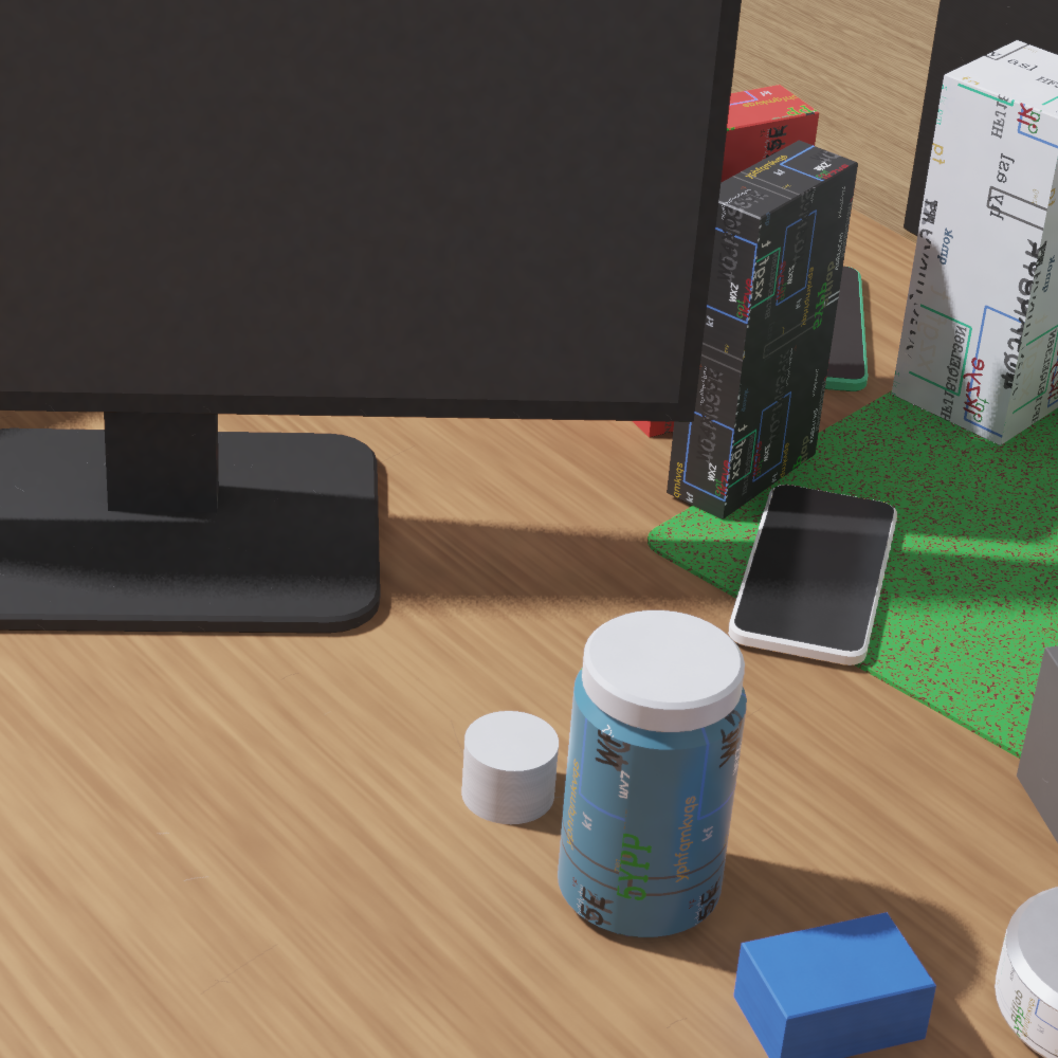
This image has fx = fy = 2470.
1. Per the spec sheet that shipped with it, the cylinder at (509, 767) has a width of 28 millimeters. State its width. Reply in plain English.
28 millimeters wide.
